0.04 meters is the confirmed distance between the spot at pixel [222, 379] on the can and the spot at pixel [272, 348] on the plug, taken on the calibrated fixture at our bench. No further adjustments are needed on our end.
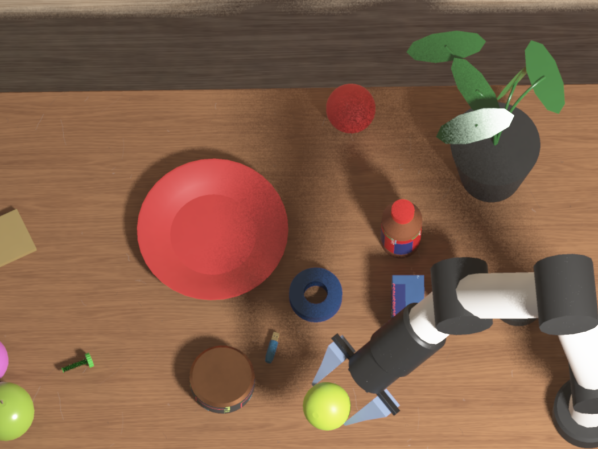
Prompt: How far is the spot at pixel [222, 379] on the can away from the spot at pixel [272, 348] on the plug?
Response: Straight line: 0.04 meters.

